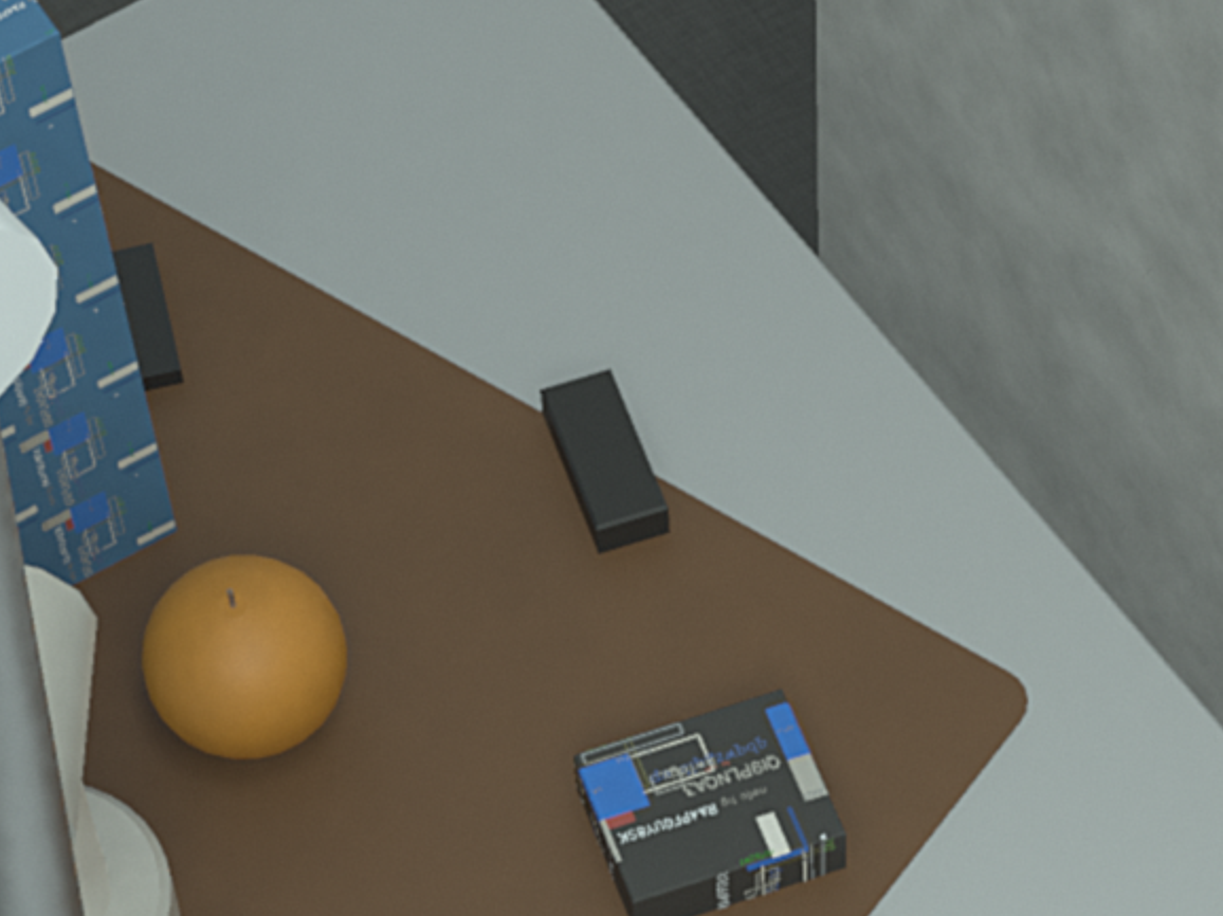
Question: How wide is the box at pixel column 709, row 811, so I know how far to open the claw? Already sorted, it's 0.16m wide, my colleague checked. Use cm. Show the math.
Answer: Physical span = 16.0 cm, as given
There's nothing to calculate: the width is 16.0 cm.
